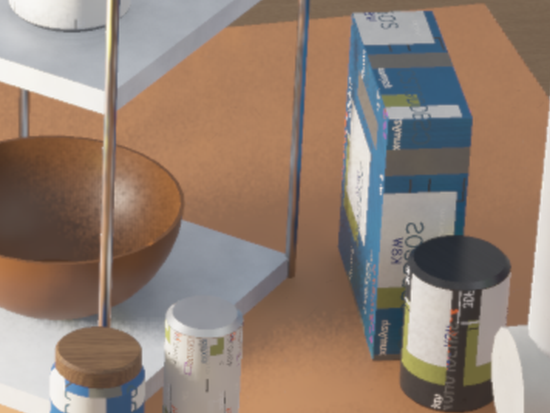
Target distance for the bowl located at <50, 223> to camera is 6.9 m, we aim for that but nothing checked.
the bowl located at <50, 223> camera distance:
3.23 m.
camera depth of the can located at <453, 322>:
3.05 m.
